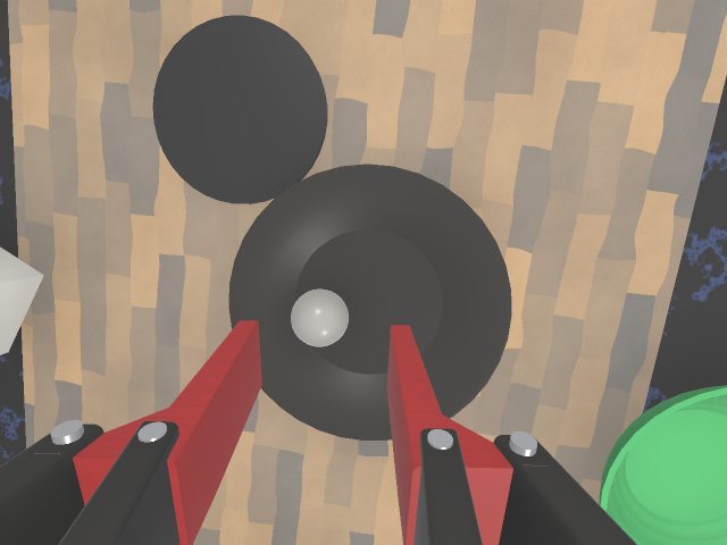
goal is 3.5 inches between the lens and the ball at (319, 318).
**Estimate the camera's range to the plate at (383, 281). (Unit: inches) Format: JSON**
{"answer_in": 8.1}

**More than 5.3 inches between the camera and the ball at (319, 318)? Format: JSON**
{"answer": true}

